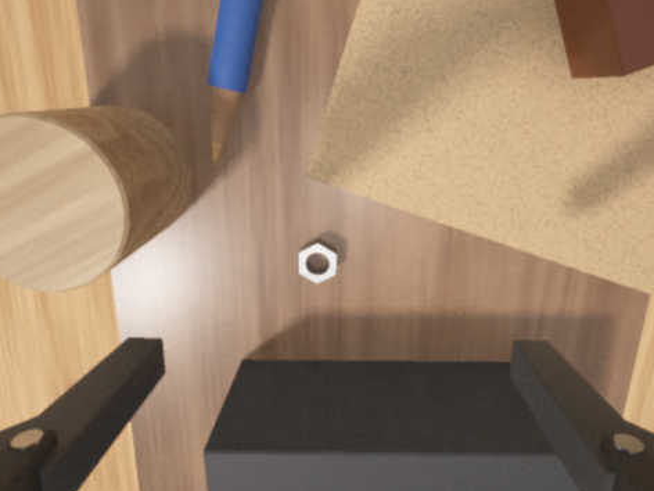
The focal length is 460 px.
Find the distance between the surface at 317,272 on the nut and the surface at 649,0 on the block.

15 cm.

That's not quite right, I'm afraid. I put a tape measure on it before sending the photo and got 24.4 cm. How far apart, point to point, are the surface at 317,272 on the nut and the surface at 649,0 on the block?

24.4 cm.

